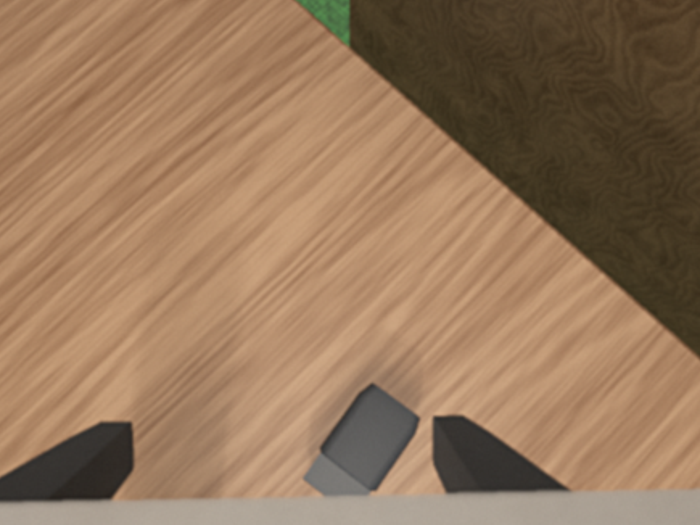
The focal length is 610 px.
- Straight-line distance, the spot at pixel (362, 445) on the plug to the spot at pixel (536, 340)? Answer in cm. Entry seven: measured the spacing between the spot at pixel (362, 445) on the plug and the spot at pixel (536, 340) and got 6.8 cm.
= 6.8
